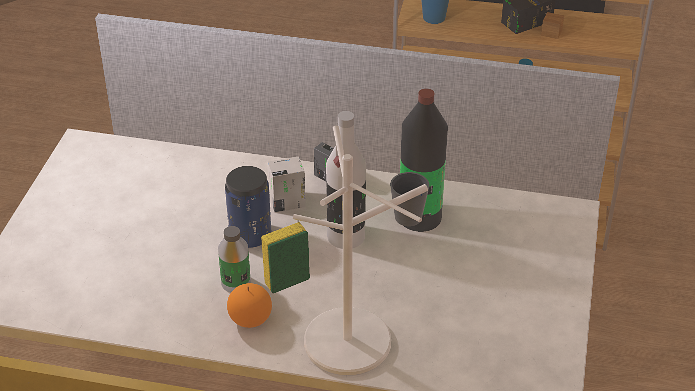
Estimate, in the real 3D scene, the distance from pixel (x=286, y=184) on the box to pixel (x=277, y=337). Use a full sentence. As the crow flies, pixel (x=286, y=184) on the box to pixel (x=277, y=337) is 0.4 m.
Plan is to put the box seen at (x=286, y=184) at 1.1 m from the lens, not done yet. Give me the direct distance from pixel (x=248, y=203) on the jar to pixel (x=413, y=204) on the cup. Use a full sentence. The distance from pixel (x=248, y=203) on the jar to pixel (x=413, y=204) on the cup is 0.4 m.
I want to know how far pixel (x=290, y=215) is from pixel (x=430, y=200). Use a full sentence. Going straight from pixel (x=290, y=215) to pixel (x=430, y=200) covers 0.3 m.
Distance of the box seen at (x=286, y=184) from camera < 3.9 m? Yep.
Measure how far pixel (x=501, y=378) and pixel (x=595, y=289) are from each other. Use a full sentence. In the real scene, pixel (x=501, y=378) and pixel (x=595, y=289) are separated by 1.5 m, point to point.
